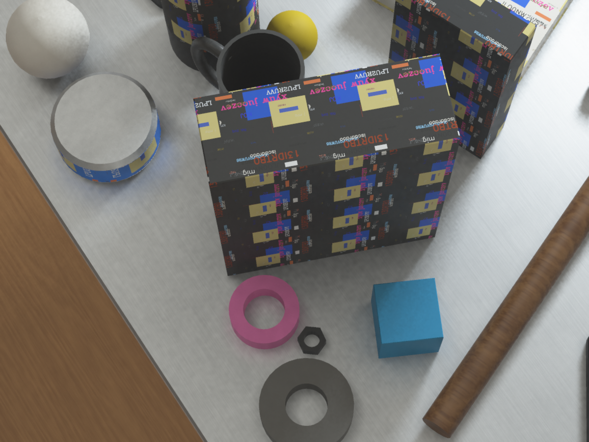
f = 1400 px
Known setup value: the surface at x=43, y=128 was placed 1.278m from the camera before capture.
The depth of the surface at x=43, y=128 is 1.278m.
